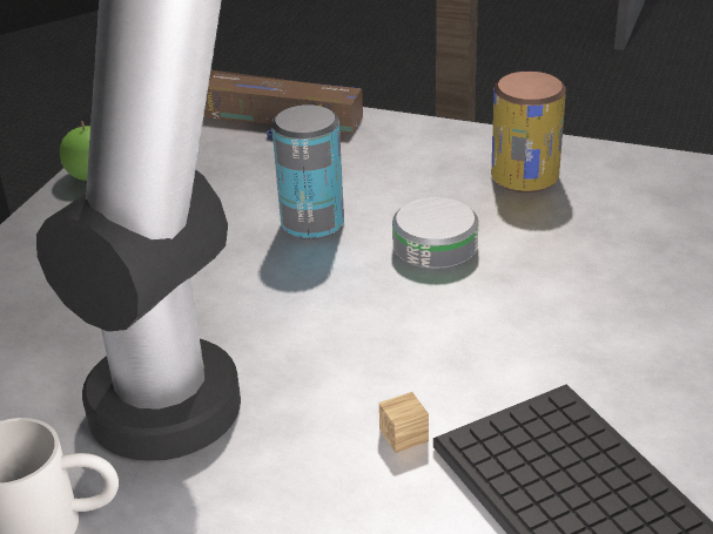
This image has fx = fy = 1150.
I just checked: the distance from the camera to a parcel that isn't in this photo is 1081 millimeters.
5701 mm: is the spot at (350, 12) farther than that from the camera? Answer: no
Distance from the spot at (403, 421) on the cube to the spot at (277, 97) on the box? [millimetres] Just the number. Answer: 573
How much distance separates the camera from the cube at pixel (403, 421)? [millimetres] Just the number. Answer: 901
